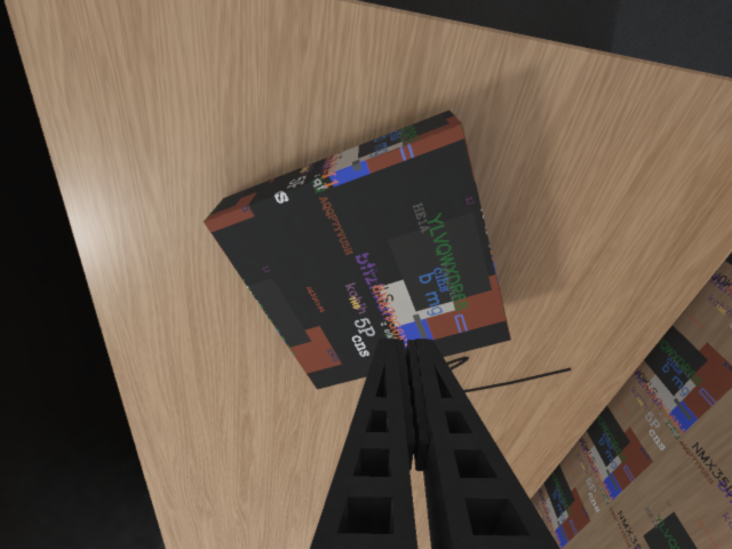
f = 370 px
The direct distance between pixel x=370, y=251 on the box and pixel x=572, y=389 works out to 0.323m.
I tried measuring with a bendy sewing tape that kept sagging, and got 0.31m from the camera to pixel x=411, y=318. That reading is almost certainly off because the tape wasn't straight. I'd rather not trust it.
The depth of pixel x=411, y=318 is 0.32m.
